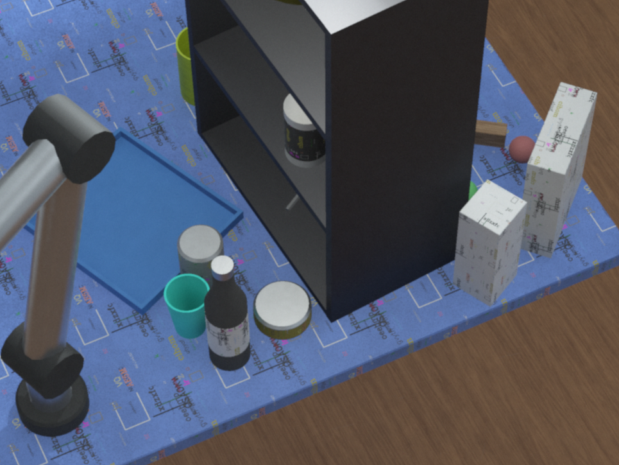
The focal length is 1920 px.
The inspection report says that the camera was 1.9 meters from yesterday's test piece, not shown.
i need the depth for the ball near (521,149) 2.9 meters.
